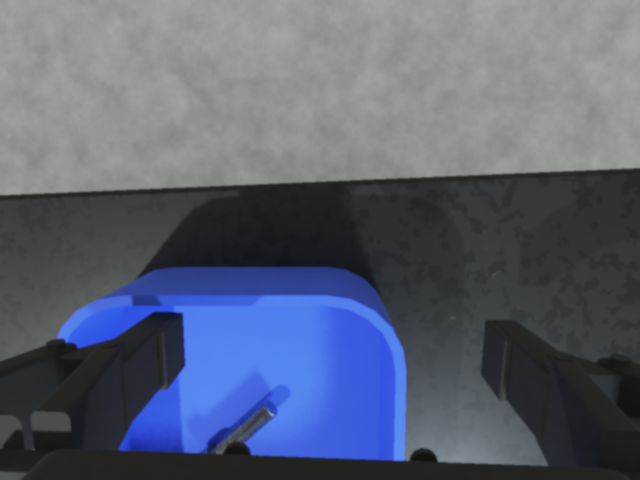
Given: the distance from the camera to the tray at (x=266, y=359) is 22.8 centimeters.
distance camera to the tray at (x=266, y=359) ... 22.8 centimeters.
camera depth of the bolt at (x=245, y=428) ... 22.2 centimeters.
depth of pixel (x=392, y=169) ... 117.5 centimeters.
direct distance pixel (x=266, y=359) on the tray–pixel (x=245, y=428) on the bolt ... 3.8 centimeters.
